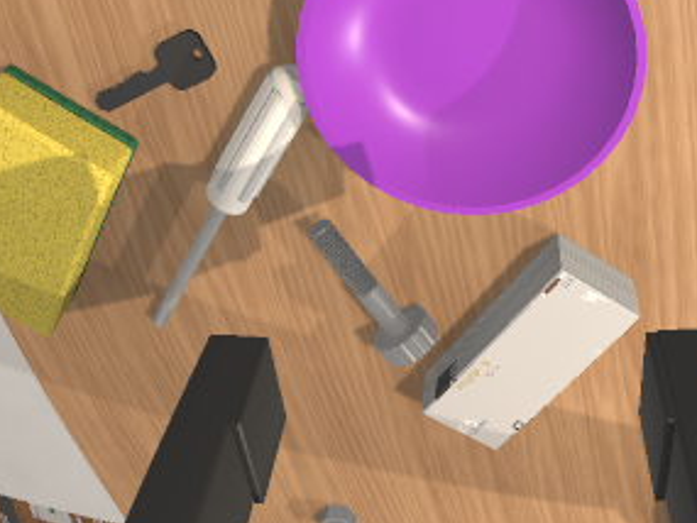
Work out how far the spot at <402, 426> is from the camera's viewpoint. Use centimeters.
About 38.2 cm
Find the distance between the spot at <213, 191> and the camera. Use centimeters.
About 30.6 cm
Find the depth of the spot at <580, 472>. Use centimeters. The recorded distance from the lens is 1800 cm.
I think there's been a mix-up: it looks like 38.6 cm, not 1800 cm.
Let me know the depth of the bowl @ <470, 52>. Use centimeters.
About 27.2 cm
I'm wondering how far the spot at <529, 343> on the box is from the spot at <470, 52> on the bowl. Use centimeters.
About 10.8 cm
